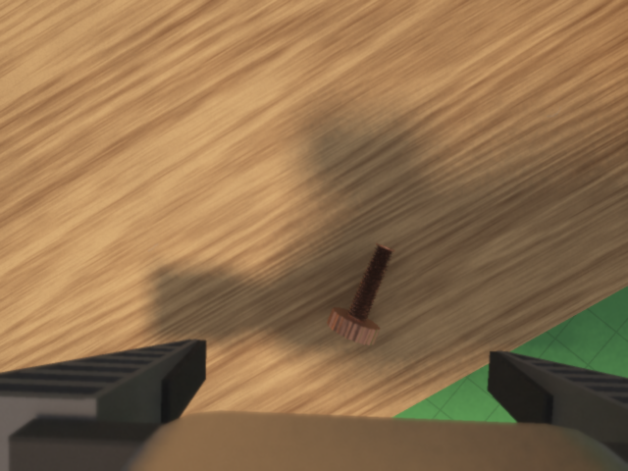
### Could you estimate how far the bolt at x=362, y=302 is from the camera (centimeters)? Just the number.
13.7

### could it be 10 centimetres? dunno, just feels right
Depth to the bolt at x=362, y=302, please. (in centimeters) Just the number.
13.7

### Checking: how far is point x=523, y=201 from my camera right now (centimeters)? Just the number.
14.7

